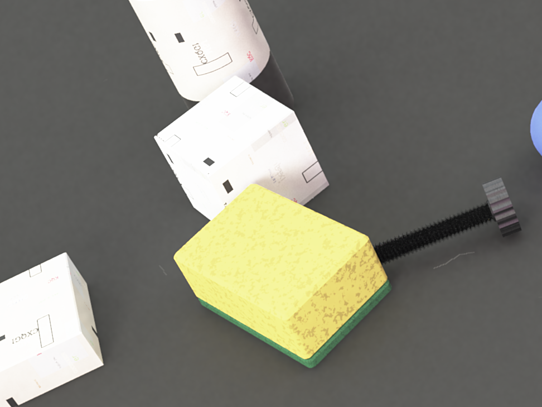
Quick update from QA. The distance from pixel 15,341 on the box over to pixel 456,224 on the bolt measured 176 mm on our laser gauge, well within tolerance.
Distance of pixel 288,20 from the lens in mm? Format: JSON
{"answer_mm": 703}
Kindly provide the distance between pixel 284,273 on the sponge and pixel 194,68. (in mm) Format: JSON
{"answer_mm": 123}
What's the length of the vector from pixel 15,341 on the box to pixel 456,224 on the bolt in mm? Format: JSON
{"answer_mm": 176}
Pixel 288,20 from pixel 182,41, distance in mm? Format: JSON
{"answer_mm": 109}
